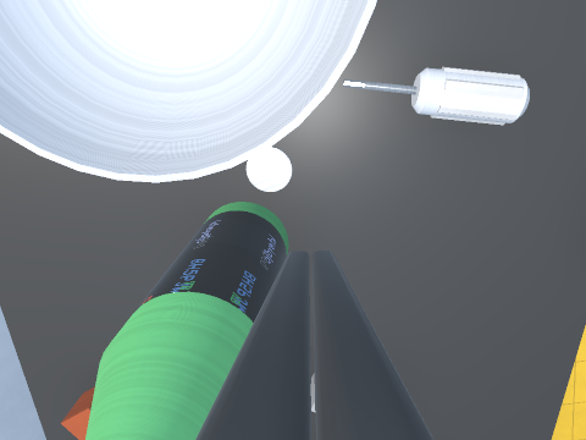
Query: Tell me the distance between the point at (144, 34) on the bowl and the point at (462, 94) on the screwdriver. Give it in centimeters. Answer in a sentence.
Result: The segment joining the point at (144, 34) on the bowl and the point at (462, 94) on the screwdriver has a length of 15 cm.
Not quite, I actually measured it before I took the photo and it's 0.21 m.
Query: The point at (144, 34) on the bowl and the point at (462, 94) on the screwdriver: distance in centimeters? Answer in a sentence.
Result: Going straight from the point at (144, 34) on the bowl to the point at (462, 94) on the screwdriver covers 21 cm.
